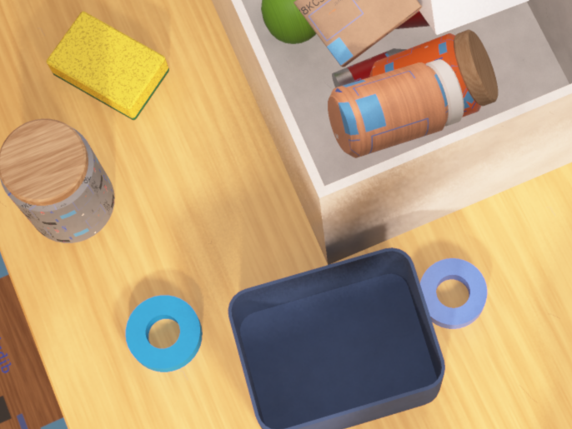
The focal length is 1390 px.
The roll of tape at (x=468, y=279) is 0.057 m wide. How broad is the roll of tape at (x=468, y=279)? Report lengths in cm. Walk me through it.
Physical span ≈ 5.7 cm (as stated)
Answer: 5.7 cm
